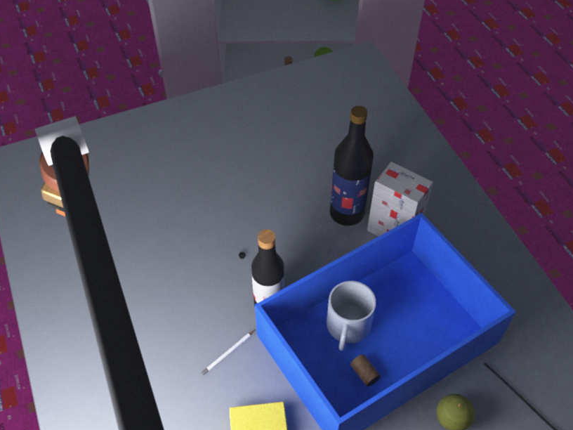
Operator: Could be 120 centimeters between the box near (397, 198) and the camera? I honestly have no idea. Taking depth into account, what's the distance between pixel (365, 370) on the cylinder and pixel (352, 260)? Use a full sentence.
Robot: The direct distance between pixel (365, 370) on the cylinder and pixel (352, 260) works out to 20.6 centimeters.
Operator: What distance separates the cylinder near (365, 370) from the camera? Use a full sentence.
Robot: In camera coordinates, the cylinder near (365, 370) has a depth of 125.6 centimeters.
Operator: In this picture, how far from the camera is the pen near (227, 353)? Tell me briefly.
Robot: The depth at the pen near (227, 353) is 130.5 centimeters.
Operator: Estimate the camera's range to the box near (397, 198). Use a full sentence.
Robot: Measured from the camera, the box near (397, 198) is 134.9 centimeters away.
